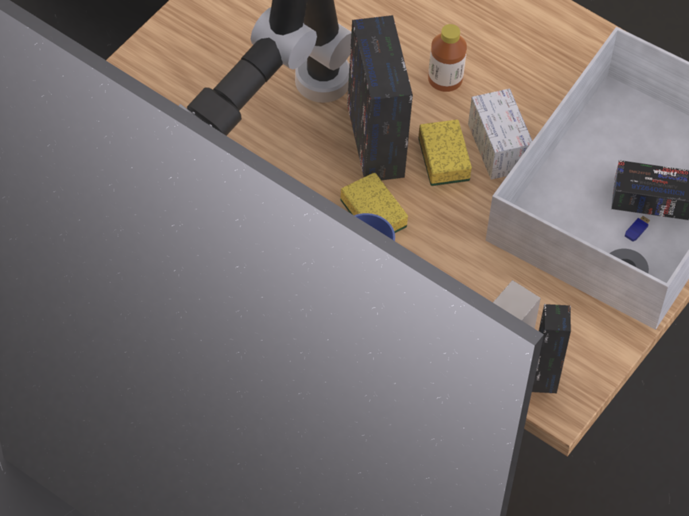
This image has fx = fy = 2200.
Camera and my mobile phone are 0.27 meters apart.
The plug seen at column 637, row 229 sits 3.45 meters from the camera.
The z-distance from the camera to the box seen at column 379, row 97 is 3.32 meters.
